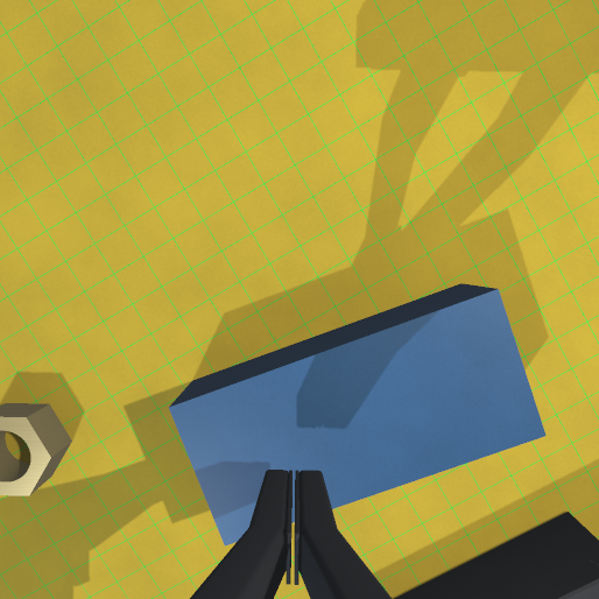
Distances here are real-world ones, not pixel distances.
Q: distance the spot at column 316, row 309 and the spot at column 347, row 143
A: About 2.7 inches, straight-line.
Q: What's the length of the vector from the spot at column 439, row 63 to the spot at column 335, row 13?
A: My estimate is 1.8 inches.
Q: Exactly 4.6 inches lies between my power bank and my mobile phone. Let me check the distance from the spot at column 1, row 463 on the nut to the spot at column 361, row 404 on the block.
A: ~6 inches
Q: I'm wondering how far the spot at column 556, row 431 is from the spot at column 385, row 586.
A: Around 3.9 inches, point to point.
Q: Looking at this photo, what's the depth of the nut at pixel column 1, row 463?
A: Somewhere near 7.4 inches.
